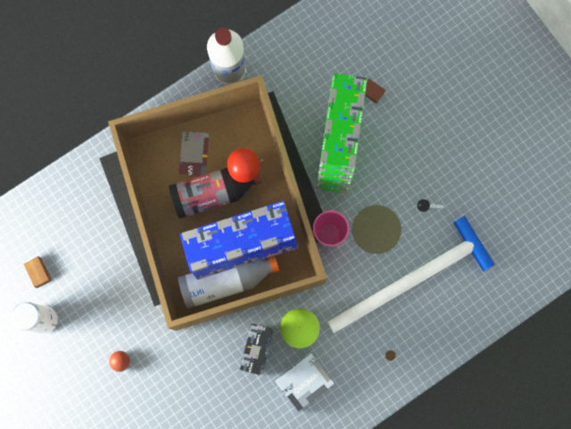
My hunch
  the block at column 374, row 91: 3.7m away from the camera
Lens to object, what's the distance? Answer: The depth is 1.85m.
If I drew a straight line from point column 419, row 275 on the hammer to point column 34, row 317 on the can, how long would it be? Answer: Estimated: 0.72m.
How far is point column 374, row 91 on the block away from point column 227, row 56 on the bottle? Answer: Approximately 0.31m.
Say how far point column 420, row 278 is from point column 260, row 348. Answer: Around 0.36m, point to point.
